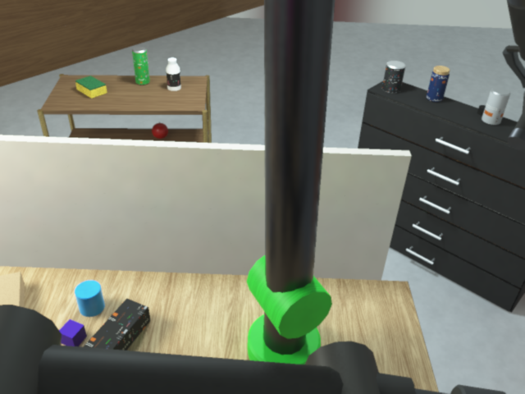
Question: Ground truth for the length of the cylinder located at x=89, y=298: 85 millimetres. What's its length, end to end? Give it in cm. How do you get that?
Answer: Physical size = 8.5 cm (from the question)
Answer: 8.5 cm
